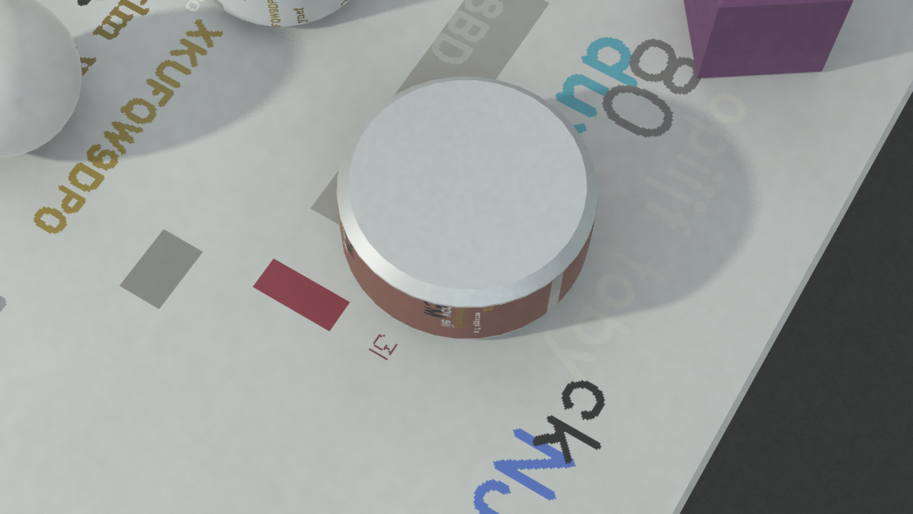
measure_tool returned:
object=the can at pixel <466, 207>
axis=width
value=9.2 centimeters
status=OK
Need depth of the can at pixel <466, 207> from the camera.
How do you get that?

Physical span = 9.2 cm (from the question)
Endpoints: (338, 208), (596, 208)
Span in the image = 596 − 338 = 258 px
Focal length ≈ 1450 px
Distance from the camera = focal length × physical span ÷ span in the image = 1450 × 9.2 ÷ 258 = 51.7 cm
